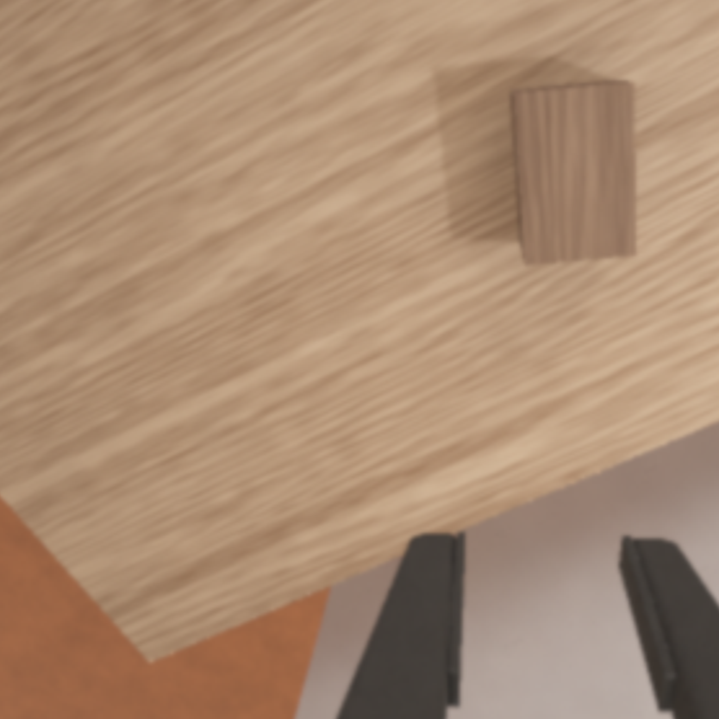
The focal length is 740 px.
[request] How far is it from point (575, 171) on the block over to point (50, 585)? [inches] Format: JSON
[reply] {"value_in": 59}
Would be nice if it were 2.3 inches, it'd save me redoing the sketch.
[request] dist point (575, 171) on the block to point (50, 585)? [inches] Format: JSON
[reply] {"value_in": 59}
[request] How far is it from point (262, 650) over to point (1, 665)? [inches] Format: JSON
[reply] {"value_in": 21.5}
